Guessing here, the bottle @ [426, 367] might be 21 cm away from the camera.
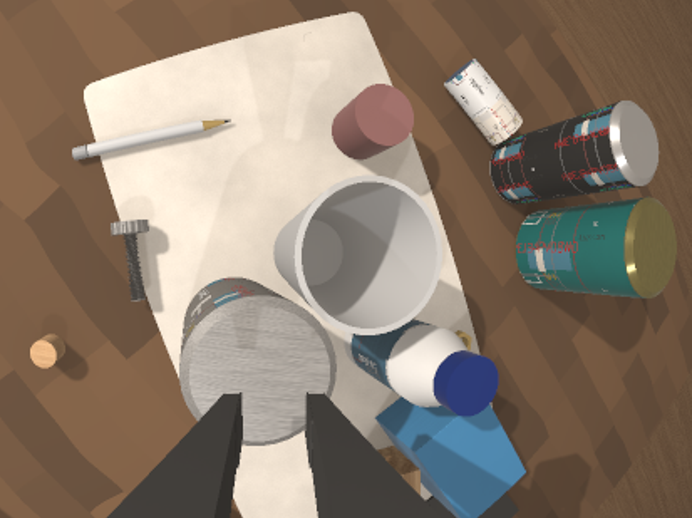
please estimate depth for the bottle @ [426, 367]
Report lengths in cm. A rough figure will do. 23 cm
